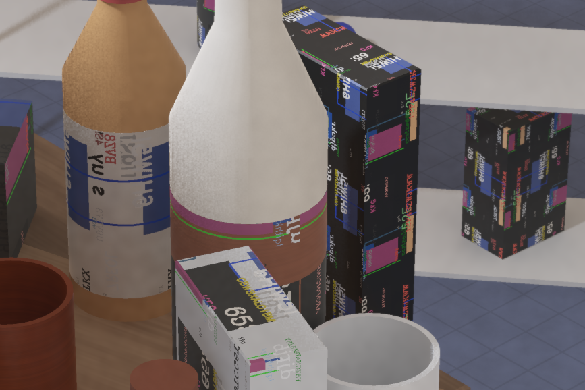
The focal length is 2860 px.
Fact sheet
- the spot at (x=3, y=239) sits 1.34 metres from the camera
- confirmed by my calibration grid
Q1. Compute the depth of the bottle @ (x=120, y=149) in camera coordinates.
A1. The camera is 1.27 metres from the bottle @ (x=120, y=149).

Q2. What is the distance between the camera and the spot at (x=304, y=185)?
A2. That's 1.15 metres.

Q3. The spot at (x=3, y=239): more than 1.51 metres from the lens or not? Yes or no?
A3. no

